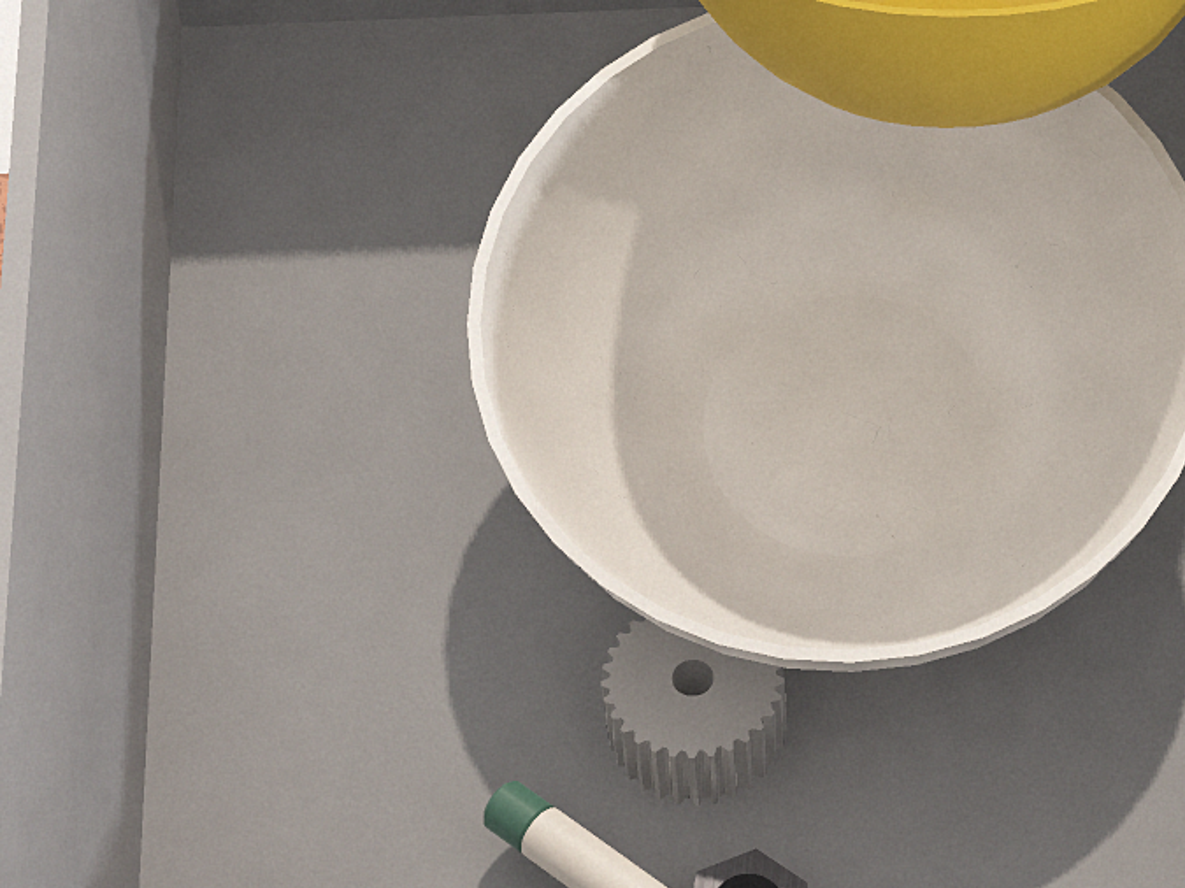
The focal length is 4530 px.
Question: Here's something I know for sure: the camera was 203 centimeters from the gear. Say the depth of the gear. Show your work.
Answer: Depth ≈ 203.0 cm, as given
No estimate is needed, so the answer is 203.0 cm.
